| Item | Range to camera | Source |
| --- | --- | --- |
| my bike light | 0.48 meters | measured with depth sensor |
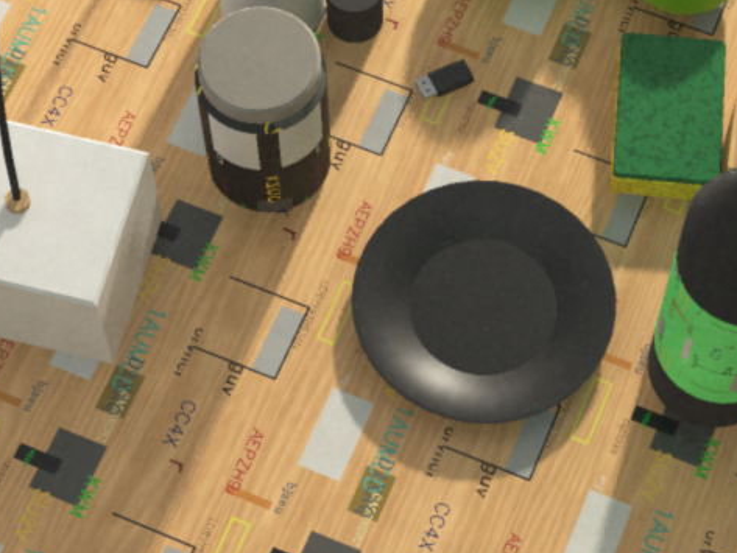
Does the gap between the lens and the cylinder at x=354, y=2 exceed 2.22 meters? nope
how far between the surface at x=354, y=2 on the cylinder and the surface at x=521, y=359 0.25 meters
